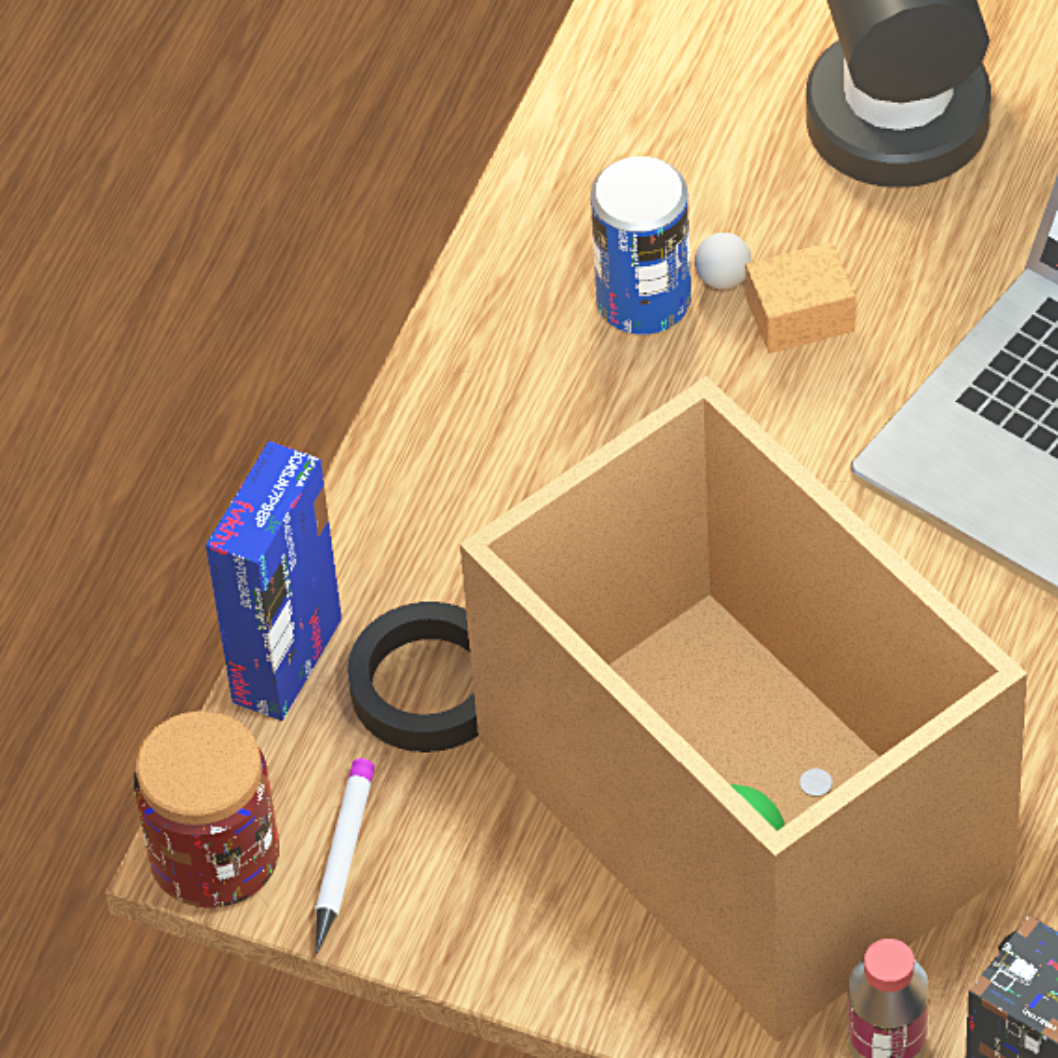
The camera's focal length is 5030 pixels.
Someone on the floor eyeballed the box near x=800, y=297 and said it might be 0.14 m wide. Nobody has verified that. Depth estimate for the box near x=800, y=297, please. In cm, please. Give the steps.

Actual span ≈ 7.0 cm
Edges: (751, 310), (850, 284)
Span in pixels = √((850 − 751)² + (310 − 284)²) = 102 px
Depth = focal length × actual span / span in pixels = 5030 × 7.0 / 102 = 345.2 cm
